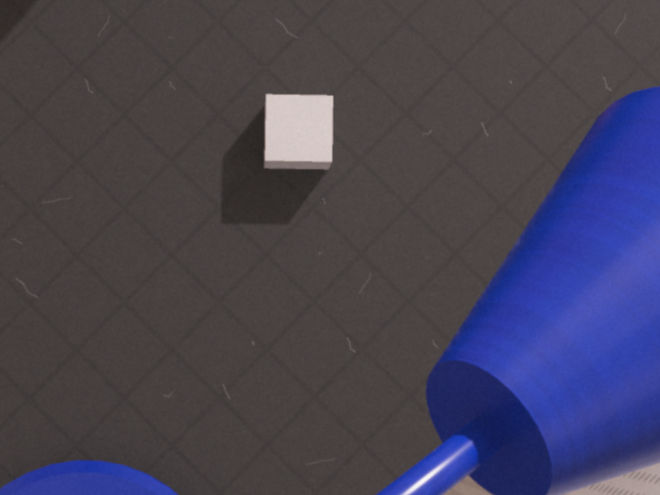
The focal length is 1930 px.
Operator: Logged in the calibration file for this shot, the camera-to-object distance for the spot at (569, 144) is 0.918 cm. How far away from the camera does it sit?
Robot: I think there's been a mix-up: it looks like 0.918 m, not 0.918 cm.
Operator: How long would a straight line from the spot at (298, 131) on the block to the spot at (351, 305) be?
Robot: Around 0.088 m
